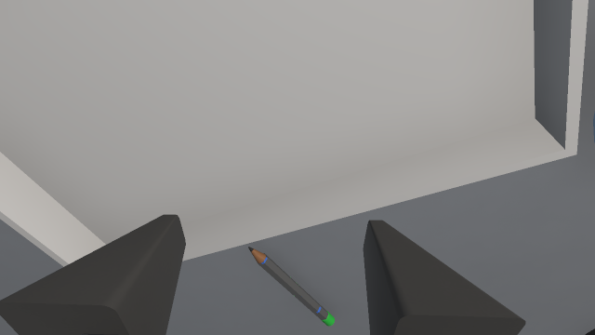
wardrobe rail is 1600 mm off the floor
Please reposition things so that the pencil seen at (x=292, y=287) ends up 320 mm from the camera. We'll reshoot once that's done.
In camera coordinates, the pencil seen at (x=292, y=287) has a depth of 297 mm.
